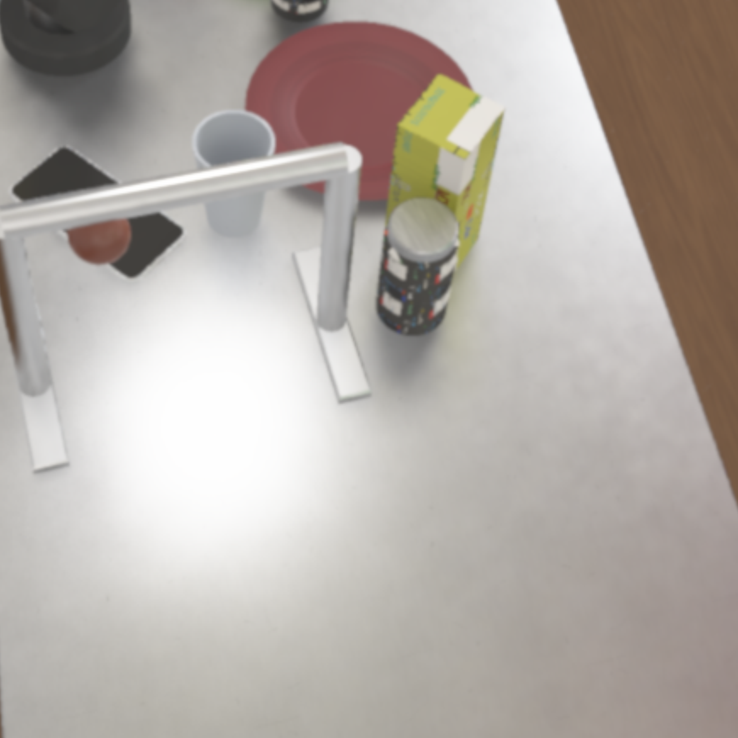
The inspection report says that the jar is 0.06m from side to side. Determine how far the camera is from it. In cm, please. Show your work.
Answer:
True span = 6.0 cm (as stated)
Opposite edges: (380, 262), (452, 271)
Apparent span = √((452 - 380)² + (271 - 262)²) = 73 px
Focal length ≈ 1600 px
Distance from the camera = focal length · true span / apparent span = 1600 · 6.0 / 73 = 131.5 cm
